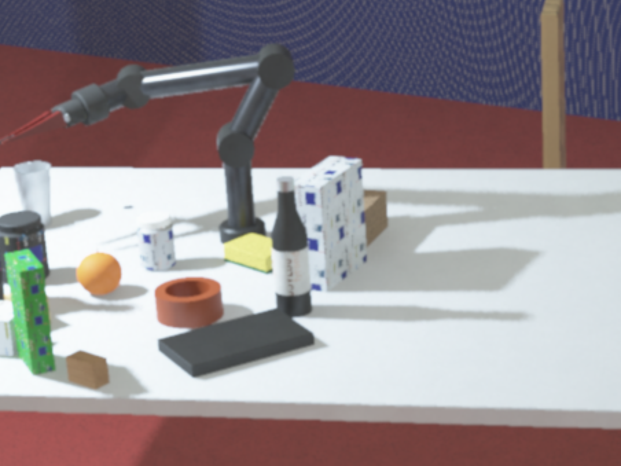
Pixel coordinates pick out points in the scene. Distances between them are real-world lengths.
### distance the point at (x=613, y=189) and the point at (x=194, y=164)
2.86 m

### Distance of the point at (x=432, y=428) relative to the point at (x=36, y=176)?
1.25 m

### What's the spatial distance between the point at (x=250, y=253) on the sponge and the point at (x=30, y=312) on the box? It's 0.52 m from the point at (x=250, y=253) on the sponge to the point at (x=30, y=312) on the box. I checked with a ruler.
0.52 m

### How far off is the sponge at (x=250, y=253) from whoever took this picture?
3.32 m

